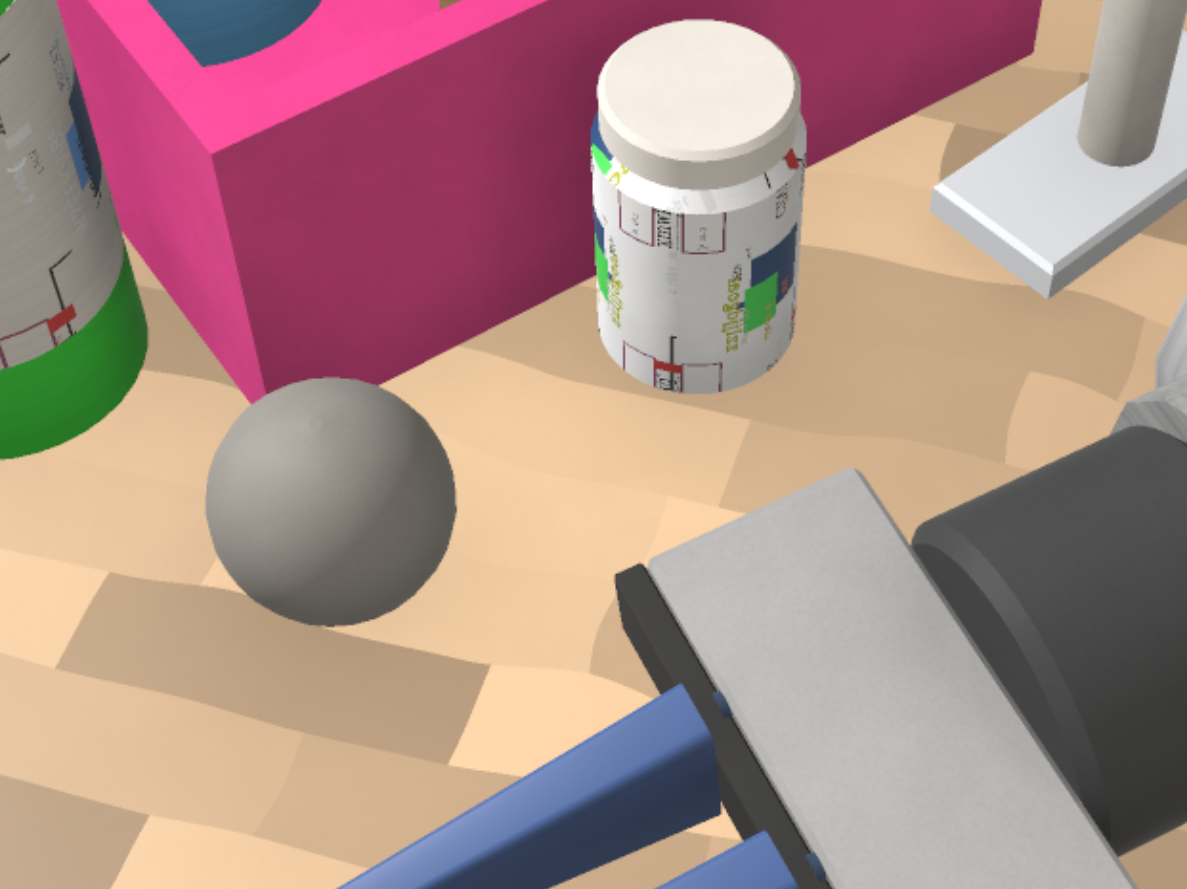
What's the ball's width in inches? about 2.6in
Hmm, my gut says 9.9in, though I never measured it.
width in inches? about 2.6in
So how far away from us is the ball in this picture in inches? about 23.6in
